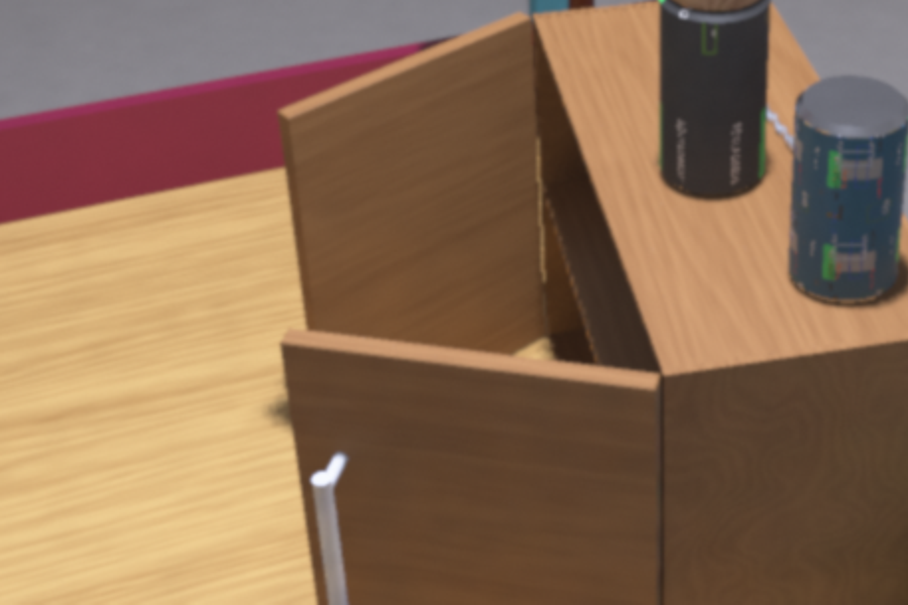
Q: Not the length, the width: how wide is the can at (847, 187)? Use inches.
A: I'd estimate 2.5 inches.
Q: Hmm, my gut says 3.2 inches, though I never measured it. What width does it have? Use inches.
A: 2.5 inches, roughly.
